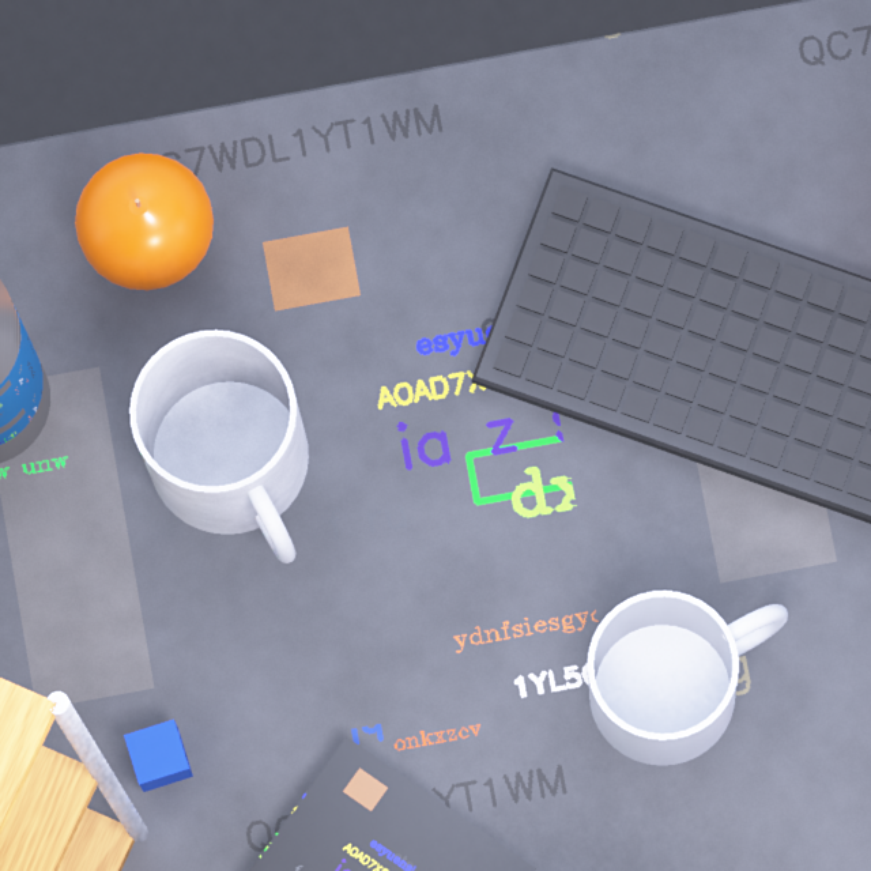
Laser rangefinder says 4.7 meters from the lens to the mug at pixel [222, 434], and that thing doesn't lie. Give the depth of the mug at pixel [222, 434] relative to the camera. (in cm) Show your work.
Depth = 470.0 cm (from the question)
So the depth is 470.0 cm.
